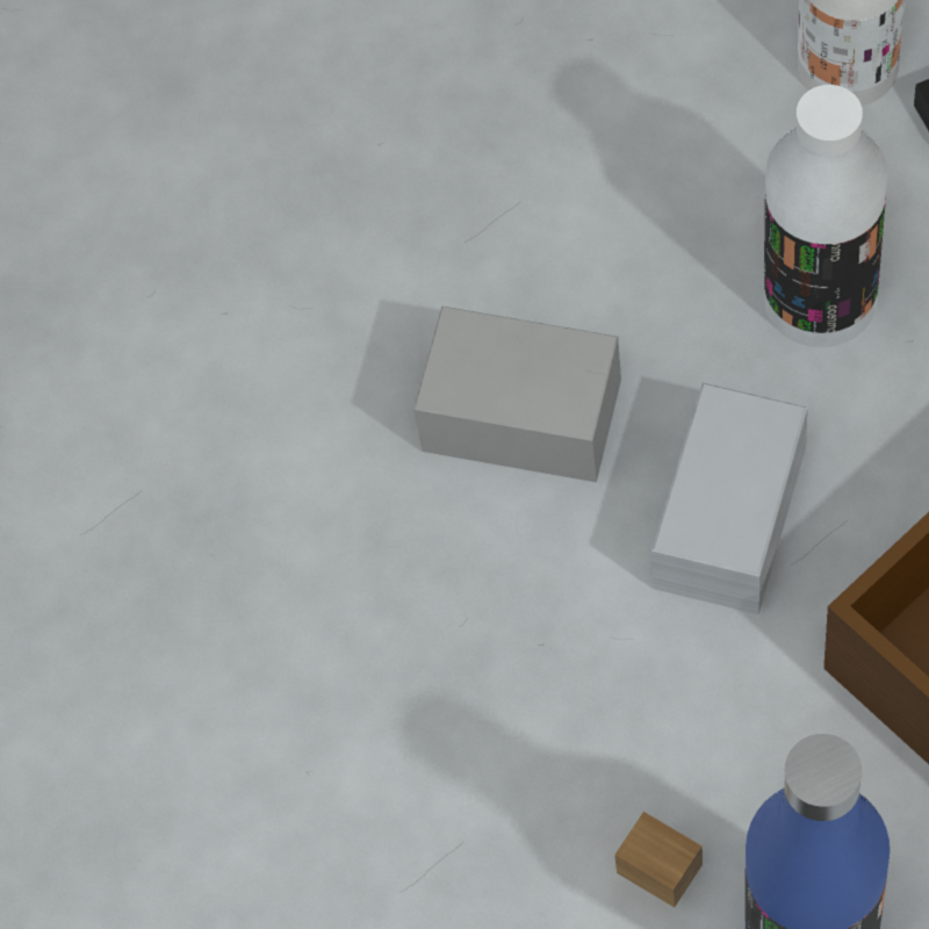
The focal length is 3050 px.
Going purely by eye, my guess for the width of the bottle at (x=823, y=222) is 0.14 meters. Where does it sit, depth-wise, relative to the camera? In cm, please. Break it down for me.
True size ~ 5.6 cm
Edges: (765, 214), (884, 217)
Apparent size = sqrt((884 - 765)**2 + (217 - 214)**2) = 119 px
Distance = focal length * true size / apparent size = 3050 * 5.6 / 119 = 143.5 cm
